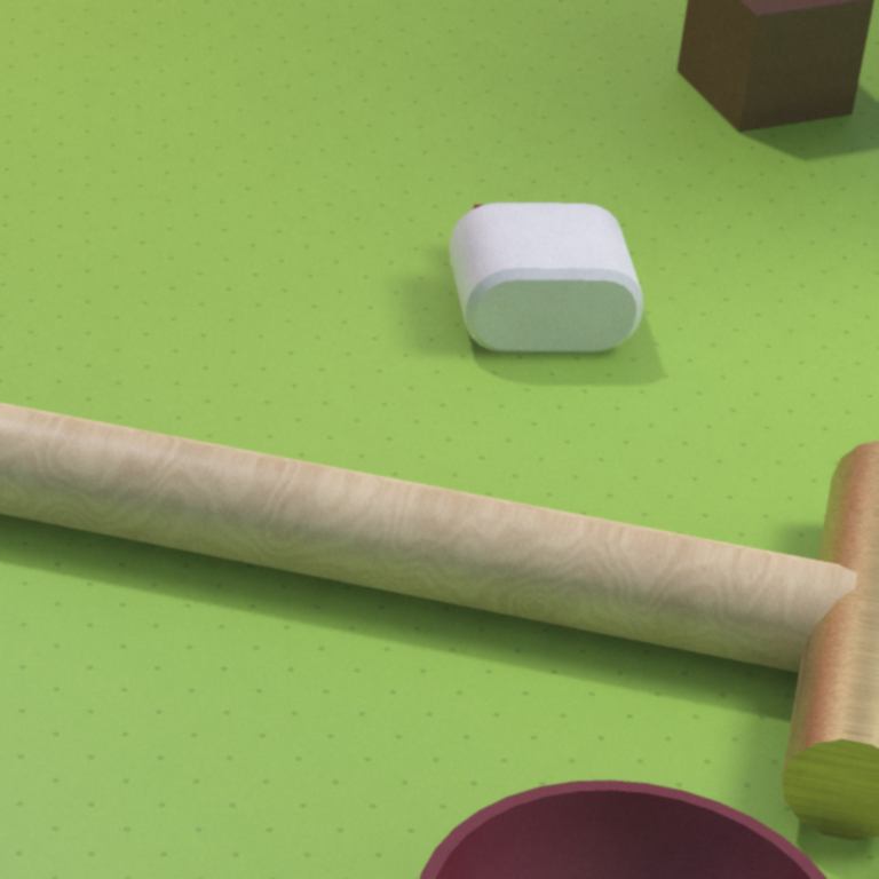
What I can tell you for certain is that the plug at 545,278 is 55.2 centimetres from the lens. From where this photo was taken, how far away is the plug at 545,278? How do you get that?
Distance = 55.2 cm, as given
So the depth is 55.2 cm.
